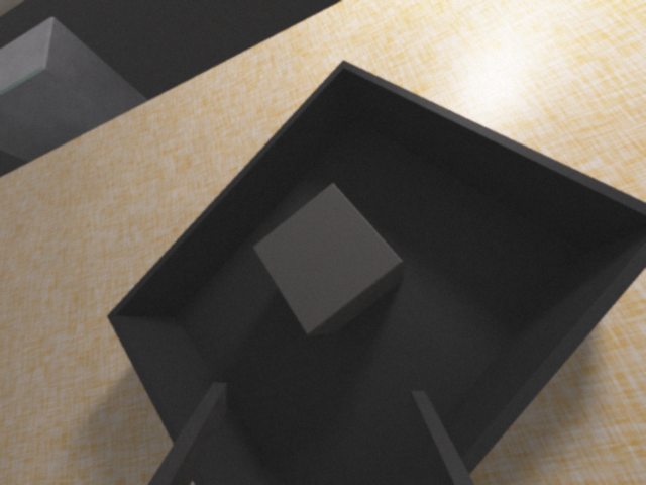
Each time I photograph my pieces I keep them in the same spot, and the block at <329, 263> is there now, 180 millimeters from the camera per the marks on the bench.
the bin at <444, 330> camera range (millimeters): 218
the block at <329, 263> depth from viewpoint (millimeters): 180
